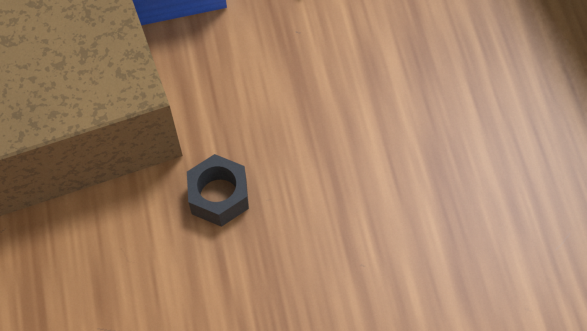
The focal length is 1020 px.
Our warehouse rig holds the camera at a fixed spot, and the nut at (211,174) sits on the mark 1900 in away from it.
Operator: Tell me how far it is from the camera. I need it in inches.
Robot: About 13 in, going by the photo. Is 1900 in a typo?
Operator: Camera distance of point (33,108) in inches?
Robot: 13 in
